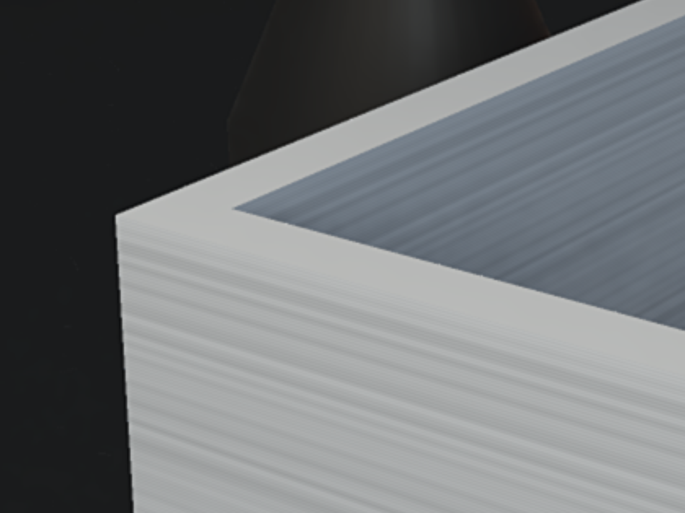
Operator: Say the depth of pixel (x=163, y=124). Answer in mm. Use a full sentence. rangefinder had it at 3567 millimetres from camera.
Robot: The camera sees pixel (x=163, y=124) at a depth of 3567 mm.
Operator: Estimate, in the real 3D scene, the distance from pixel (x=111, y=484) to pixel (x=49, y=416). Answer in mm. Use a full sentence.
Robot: The vector from pixel (x=111, y=484) to pixel (x=49, y=416) has a length of 188 mm.
